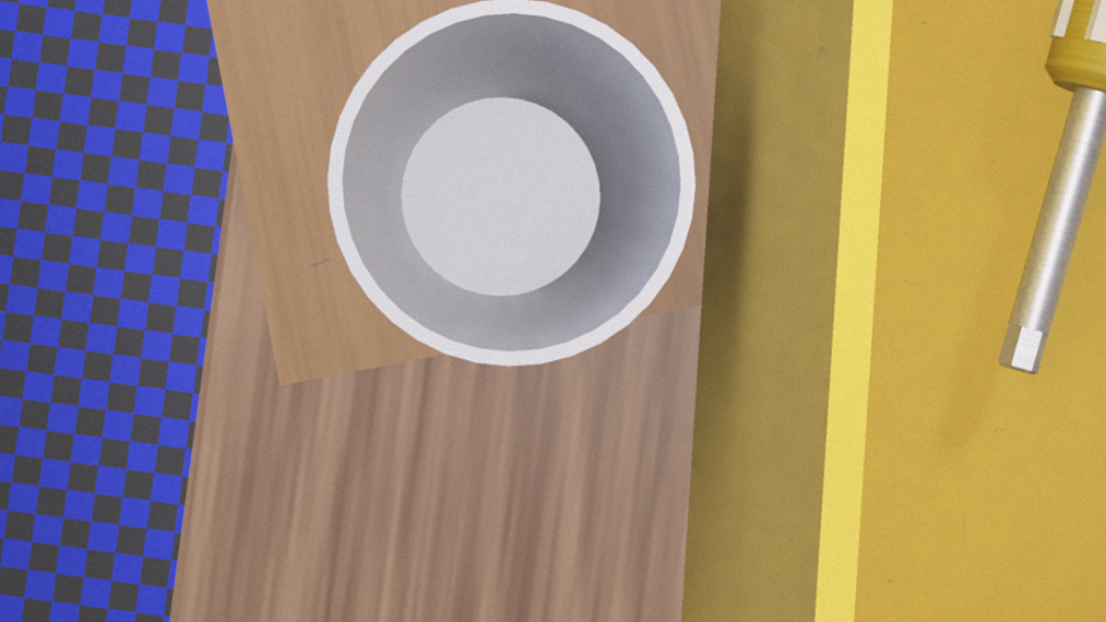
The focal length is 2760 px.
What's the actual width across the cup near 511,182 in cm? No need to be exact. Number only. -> 8
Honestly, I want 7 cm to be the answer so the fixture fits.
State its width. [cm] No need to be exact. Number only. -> 8
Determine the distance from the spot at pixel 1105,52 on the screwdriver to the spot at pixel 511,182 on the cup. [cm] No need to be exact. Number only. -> 14
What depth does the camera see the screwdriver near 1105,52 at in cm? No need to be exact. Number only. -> 64
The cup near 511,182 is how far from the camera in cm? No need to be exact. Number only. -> 67
